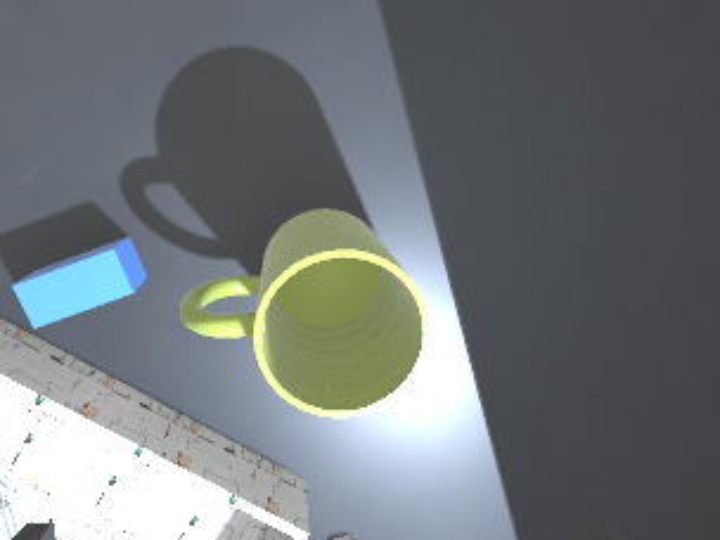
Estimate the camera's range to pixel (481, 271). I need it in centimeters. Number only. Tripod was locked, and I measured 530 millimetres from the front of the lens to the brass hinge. 118.2
